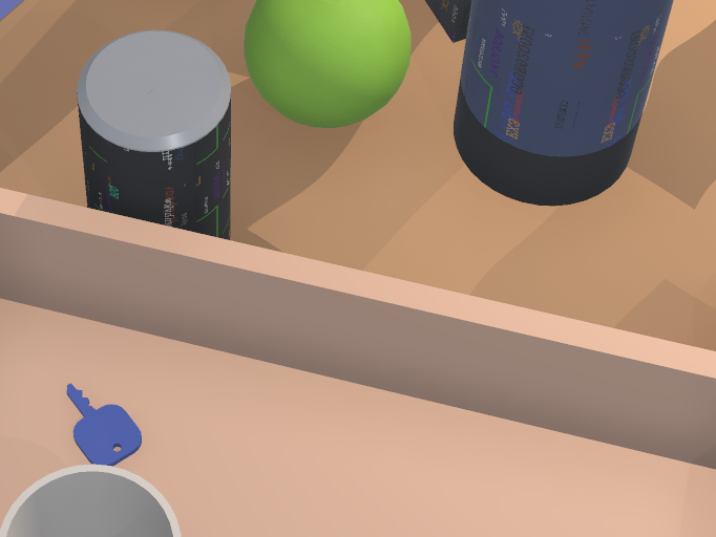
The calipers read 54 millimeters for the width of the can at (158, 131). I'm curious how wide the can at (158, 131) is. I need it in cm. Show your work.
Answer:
True span ≈ 5.4 cm, as given
No estimate is needed, so the answer is 5.4 cm.
